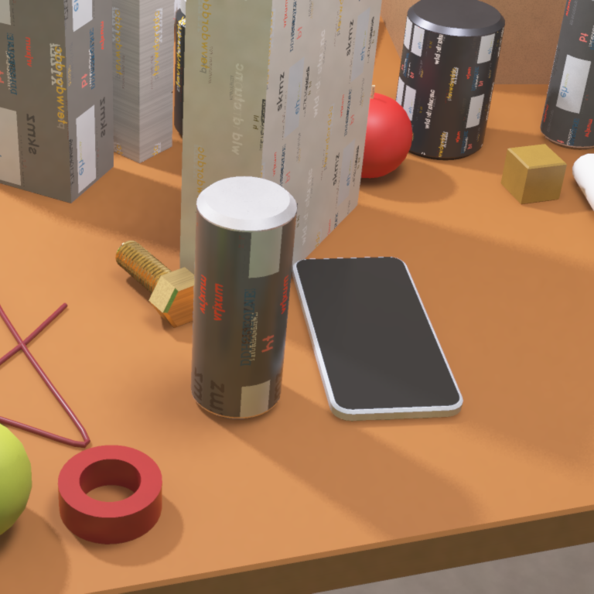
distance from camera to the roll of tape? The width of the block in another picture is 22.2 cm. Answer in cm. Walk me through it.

Real size ≈ 5.3 cm
Opposite edges: (58, 494), (162, 494)
Apparent size = 162 - 58 = 104 px
Focal length ≈ 1220 px
Distance from the camera = focal length × real size / apparent size = 1220 × 5.3 / 104 = 62.2 cm
